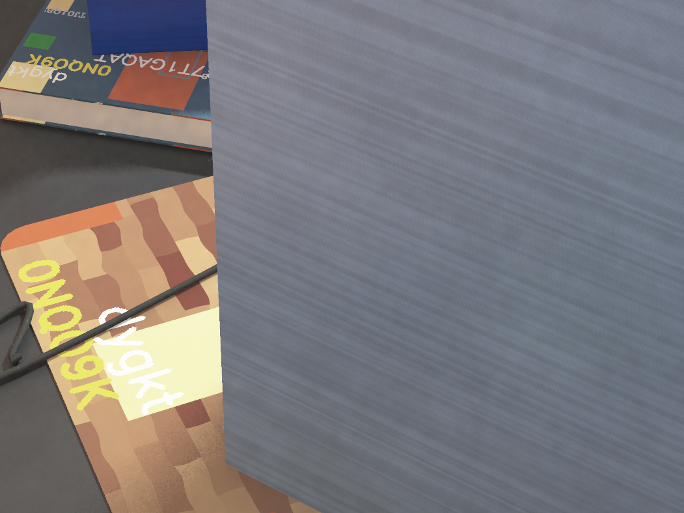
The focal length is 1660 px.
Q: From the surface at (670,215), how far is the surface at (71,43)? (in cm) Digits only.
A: 42.9
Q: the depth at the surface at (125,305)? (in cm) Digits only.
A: 69.9
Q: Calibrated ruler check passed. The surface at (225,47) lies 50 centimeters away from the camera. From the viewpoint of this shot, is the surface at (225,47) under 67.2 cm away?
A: Yes.
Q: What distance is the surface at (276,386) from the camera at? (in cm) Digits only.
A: 58.9
